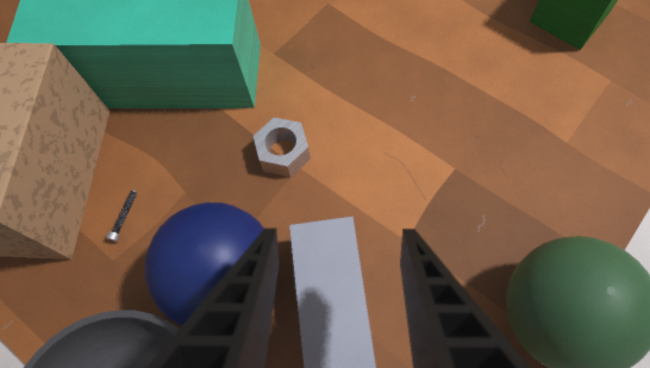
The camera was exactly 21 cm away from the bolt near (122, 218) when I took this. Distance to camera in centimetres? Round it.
21
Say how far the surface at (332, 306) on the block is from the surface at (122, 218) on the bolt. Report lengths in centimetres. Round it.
10
